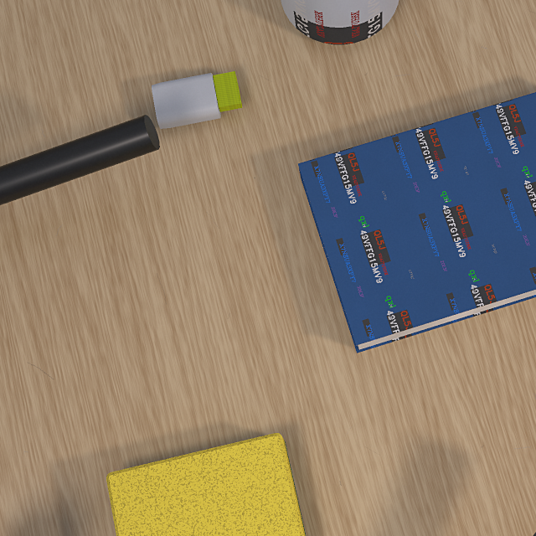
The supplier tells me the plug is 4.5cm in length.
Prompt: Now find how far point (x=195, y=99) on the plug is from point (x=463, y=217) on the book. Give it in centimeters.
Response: 15.5cm

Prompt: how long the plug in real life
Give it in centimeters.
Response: 4.5cm end to end.

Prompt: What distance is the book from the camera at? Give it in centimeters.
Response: The camera is 59.8cm from the book.

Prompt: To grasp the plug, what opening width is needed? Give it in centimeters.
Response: 2.5cm

